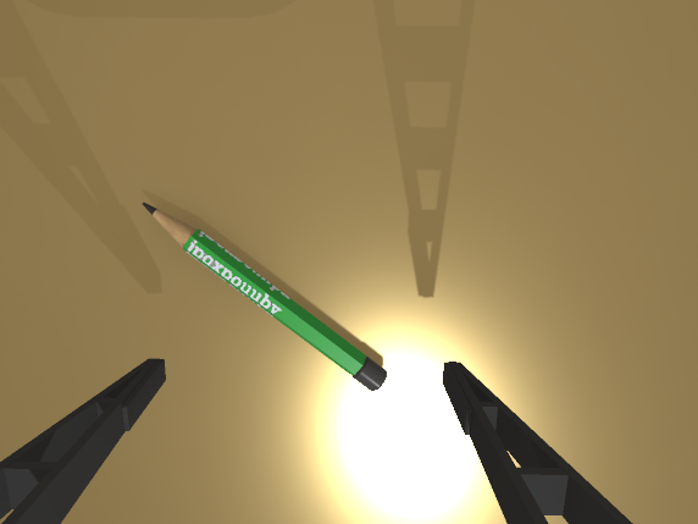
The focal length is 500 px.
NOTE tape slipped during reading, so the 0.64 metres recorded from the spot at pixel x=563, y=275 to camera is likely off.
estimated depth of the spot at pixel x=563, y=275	0.183 metres
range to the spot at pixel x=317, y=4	0.16 metres
